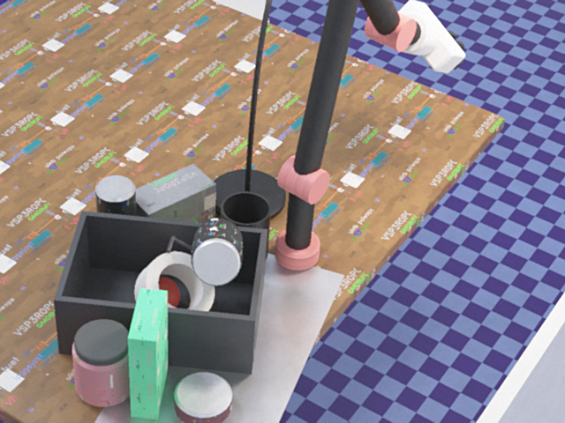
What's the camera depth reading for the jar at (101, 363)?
168 cm

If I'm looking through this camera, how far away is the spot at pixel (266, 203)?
196 cm

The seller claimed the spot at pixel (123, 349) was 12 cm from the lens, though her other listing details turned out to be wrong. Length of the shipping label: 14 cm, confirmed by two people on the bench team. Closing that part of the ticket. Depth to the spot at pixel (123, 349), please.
169 cm

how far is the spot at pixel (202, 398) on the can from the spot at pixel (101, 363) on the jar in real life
16 cm

